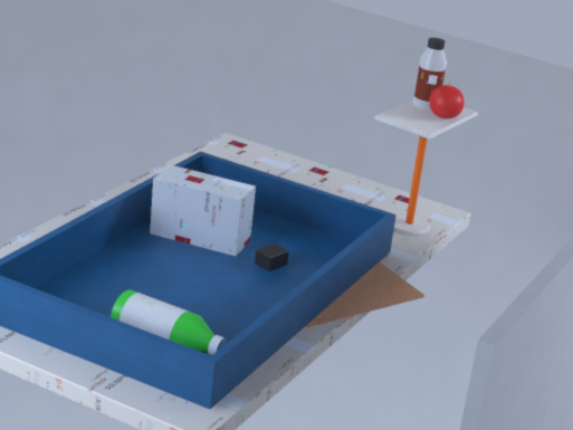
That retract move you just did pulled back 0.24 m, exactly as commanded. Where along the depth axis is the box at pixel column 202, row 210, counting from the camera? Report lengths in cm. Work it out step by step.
Actual size ≈ 17.2 cm
Edges: (152, 197), (251, 222)
Size in the image = √((251 - 152)² + (222 - 197)²) = 102 px
Focal length ≈ 1250 px
Distance from the camera = focal length × actual size / size in the image = 1250 × 17.2 / 102 = 210.8 cm
